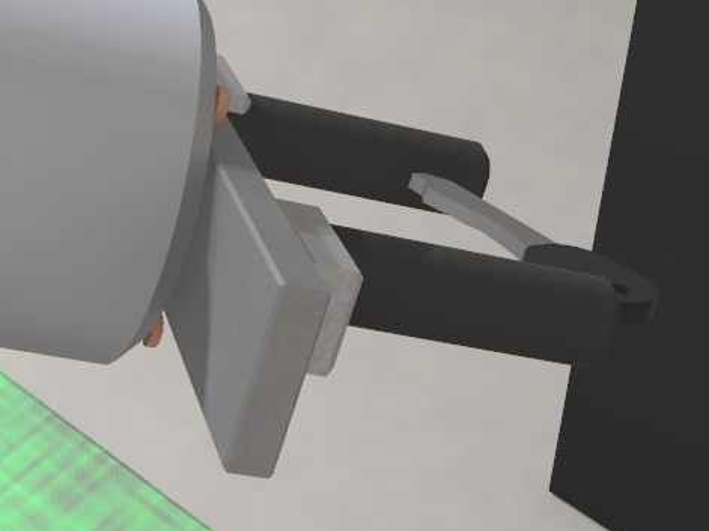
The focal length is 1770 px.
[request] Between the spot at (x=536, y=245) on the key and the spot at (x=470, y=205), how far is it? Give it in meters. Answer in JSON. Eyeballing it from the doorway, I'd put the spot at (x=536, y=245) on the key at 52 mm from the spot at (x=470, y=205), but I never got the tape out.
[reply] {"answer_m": 0.015}
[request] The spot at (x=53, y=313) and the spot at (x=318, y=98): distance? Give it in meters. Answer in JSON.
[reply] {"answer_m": 1.61}
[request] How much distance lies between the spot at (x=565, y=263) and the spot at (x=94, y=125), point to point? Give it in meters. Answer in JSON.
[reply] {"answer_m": 0.077}
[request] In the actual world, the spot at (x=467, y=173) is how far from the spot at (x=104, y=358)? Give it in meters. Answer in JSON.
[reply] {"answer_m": 0.075}
